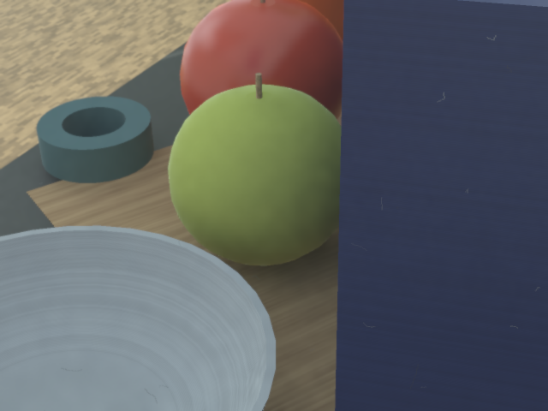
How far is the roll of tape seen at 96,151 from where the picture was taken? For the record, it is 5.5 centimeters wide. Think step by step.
True size = 5.5 cm (from the question)
Edges: (39, 147), (151, 131)
Apparent size = √((151 − 39)² + (147 − 131)²) = 113 px
Focal length ≈ 930 px
Depth = focal length × true size ÷ apparent size = 930 × 5.5 ÷ 113 = 45.3 cm
